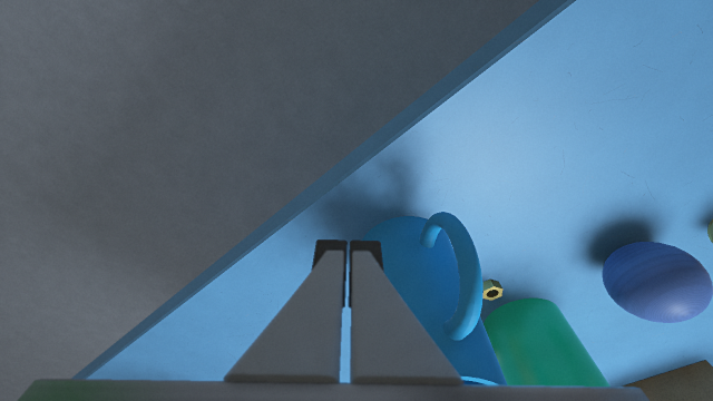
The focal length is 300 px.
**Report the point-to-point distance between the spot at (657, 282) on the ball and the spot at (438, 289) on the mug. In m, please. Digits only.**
0.156

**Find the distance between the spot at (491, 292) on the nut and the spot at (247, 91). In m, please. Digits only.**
0.937

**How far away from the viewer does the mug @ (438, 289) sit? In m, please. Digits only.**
0.165

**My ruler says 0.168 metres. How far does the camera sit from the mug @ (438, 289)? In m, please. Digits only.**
0.168

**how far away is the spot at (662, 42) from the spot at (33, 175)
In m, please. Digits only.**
1.695

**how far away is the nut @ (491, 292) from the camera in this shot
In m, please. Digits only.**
0.267

